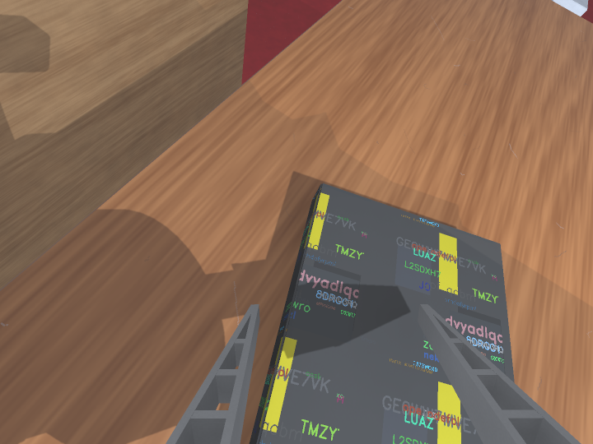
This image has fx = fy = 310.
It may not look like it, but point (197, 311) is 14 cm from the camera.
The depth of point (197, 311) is 14 cm.
